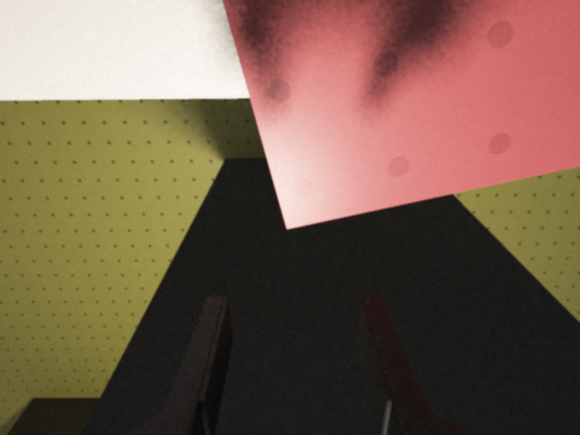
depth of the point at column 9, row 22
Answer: Its depth is about 179 mm.
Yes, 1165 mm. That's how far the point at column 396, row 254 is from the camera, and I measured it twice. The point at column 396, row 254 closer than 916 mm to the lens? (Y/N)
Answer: N
